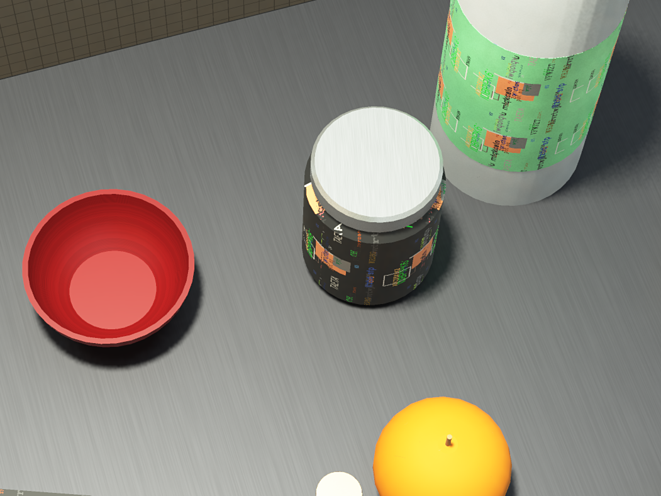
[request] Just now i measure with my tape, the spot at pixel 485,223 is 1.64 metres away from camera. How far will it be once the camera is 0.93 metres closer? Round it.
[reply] 0.71 metres.
